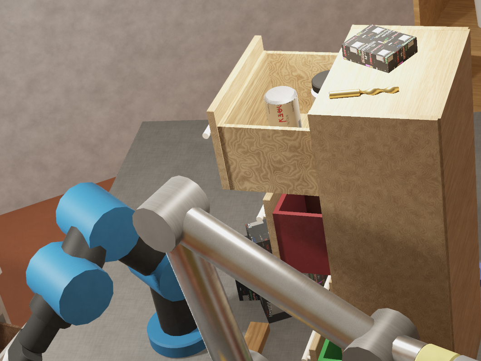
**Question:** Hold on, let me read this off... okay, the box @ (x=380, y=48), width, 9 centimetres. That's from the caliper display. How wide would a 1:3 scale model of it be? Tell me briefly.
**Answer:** That comes to 3 centimetres.

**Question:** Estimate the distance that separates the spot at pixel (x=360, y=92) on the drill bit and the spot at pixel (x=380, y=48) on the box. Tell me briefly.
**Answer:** I get 9 centimetres.

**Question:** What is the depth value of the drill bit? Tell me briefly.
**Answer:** Depth: 142 centimetres.

